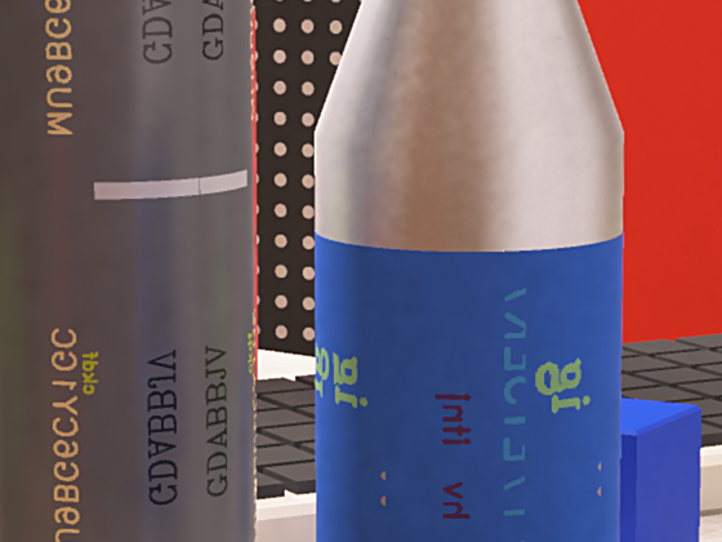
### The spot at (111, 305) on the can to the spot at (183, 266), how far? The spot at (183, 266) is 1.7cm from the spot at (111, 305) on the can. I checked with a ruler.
1.7cm.

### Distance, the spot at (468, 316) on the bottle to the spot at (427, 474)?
About 2.9cm.

